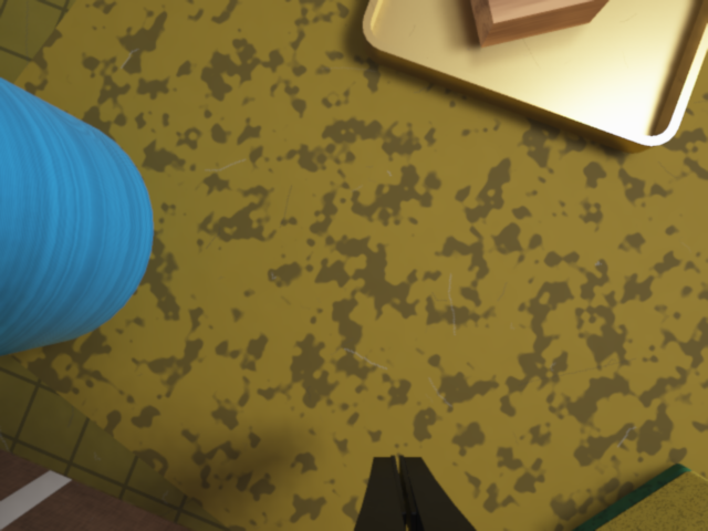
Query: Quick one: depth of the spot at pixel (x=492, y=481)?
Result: Approximately 186 millimeters.
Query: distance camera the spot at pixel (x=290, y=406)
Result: 189 millimeters or so.
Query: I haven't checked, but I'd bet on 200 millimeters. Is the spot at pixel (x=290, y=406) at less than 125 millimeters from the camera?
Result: No.
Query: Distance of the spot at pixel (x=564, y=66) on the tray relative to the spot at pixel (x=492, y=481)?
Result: About 157 millimeters.
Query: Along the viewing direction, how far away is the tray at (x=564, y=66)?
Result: I'd say 185 millimeters.
